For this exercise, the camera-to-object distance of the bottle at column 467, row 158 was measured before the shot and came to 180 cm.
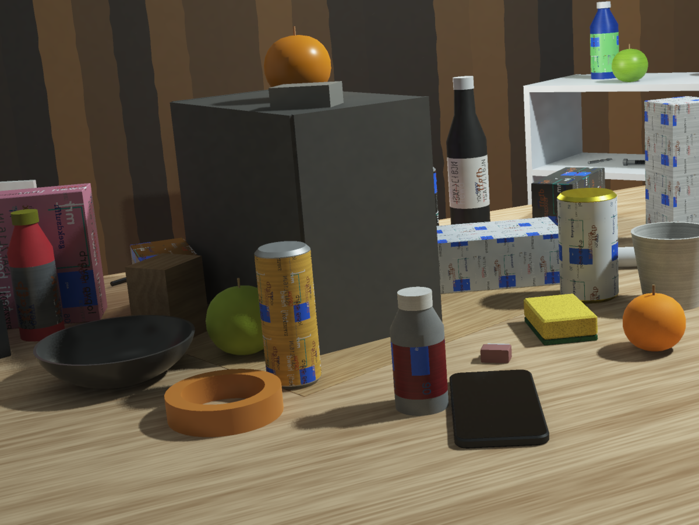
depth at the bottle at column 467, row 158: 180 cm.
